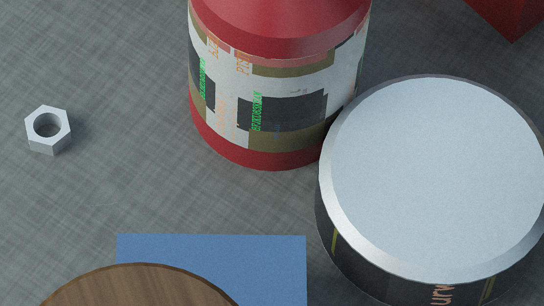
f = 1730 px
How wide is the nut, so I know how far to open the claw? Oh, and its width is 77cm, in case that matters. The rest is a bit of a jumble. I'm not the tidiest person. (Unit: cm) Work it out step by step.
77cm can't be right, so I'll go by the picture.
Depth ≈ 65.5 cm
Edges: (27, 134), (69, 125)
Apparent span = √((69 − 27)² + (134 − 125)²) = 43 px
Real span = depth × apparent span / focal length = 65.5 × 43 / 1730 = 1.6 cm
